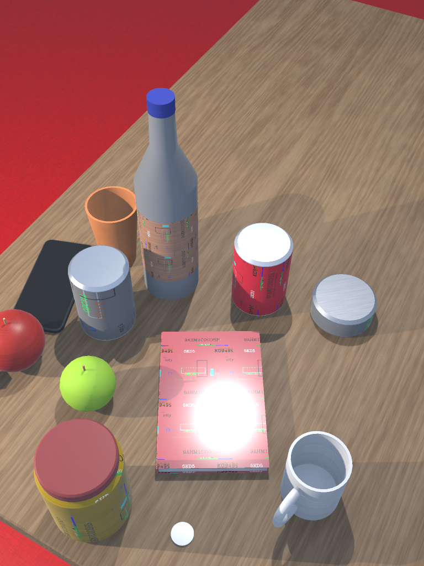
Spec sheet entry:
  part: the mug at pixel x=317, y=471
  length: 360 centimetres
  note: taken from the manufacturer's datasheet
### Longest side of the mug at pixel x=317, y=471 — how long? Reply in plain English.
360 centimetres can't be right. It looks like about 9.9 centimetres.

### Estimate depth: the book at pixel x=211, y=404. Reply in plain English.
I'd estimate 77.4 centimetres.

